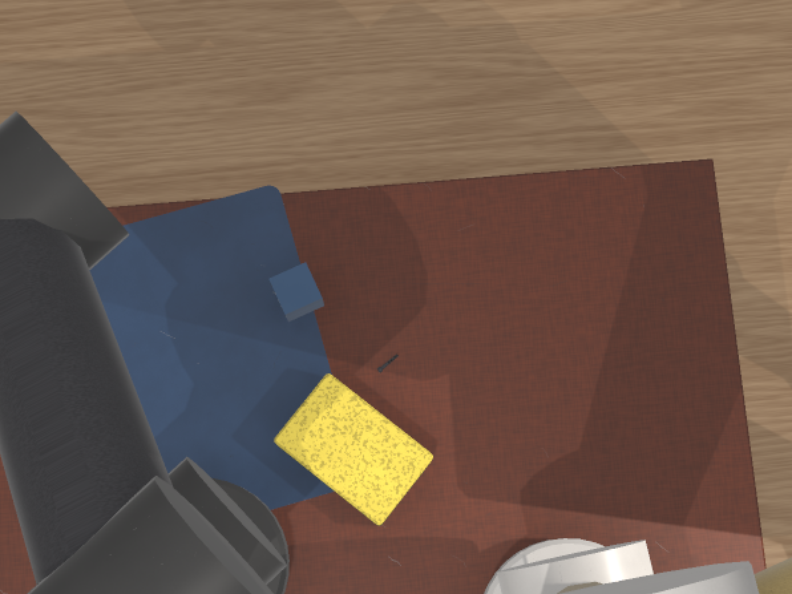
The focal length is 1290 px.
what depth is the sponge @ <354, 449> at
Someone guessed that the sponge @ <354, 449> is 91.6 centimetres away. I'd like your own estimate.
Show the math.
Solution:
Actual size ≈ 11.0 cm
Edges: (301, 407), (407, 491)
Apparent size = √((407 - 301)² + (491 - 407)²) = 135 px
Distance = focal length × actual size / apparent size = 1290 × 11.0 / 135 = 105.1 cm
